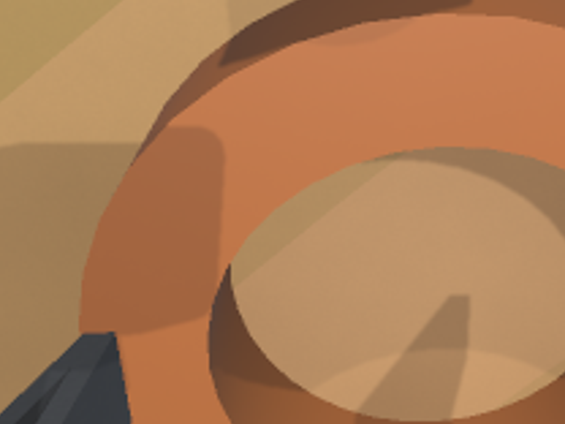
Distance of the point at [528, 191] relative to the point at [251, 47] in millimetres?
It's about 58 millimeters.

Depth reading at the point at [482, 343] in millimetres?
Estimated at 162 millimeters.

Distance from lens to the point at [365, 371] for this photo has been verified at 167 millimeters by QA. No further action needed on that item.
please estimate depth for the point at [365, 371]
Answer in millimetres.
167 millimeters, going by the figure you gave.

